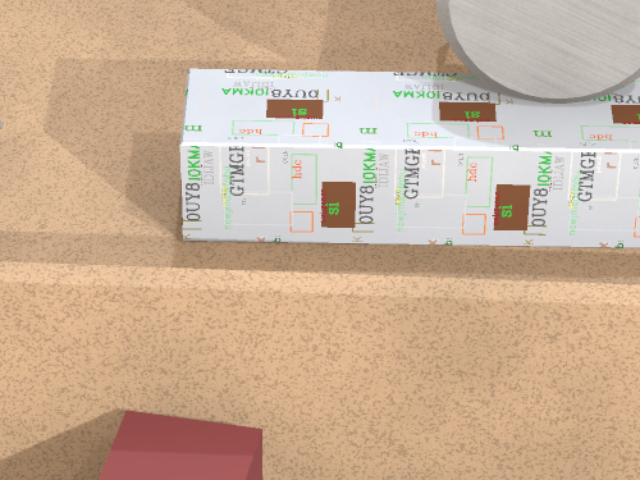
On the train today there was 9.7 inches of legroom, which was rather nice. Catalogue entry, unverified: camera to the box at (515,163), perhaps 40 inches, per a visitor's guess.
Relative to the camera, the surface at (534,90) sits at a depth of 29.9 inches.
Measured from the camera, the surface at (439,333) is 25.1 inches away.
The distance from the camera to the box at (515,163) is 29.5 inches.
